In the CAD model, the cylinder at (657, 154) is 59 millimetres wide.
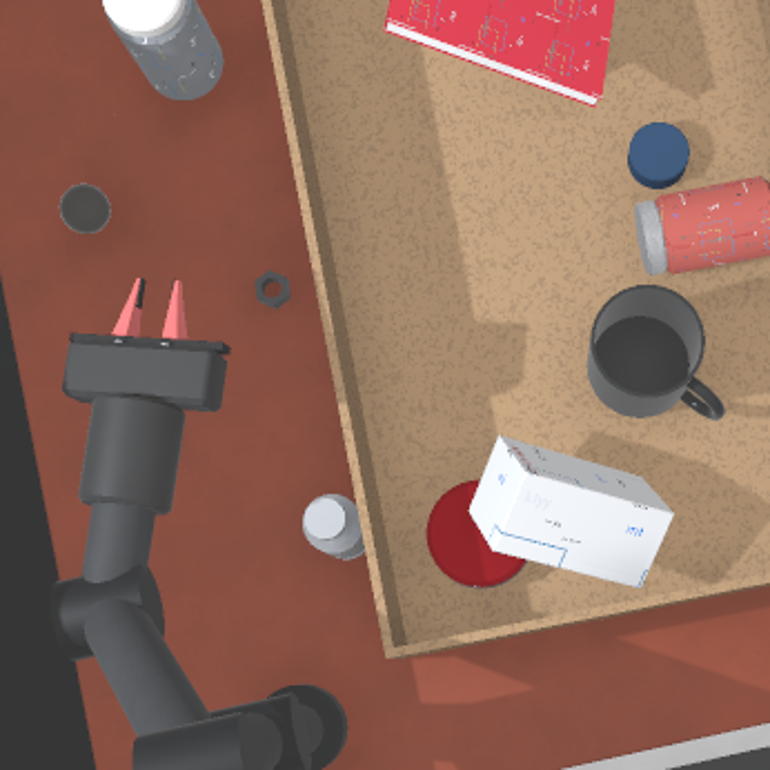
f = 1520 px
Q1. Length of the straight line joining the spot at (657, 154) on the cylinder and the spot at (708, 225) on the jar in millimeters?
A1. 107

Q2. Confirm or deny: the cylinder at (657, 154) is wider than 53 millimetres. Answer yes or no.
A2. yes

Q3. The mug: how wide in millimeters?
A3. 115

